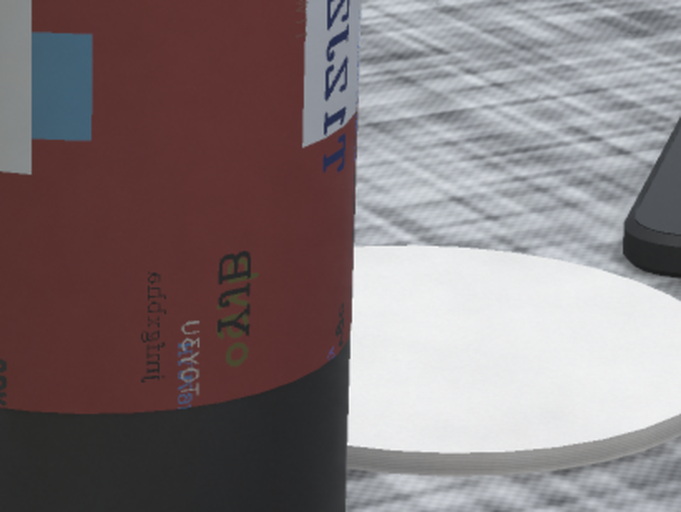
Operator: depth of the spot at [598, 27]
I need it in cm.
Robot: around 87.1 centimetres
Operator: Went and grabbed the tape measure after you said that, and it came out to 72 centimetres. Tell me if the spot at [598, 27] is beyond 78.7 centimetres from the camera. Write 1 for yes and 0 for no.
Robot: 0
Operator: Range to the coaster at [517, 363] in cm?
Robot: around 54.5 centimetres
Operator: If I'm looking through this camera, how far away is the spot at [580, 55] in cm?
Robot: around 70.2 centimetres
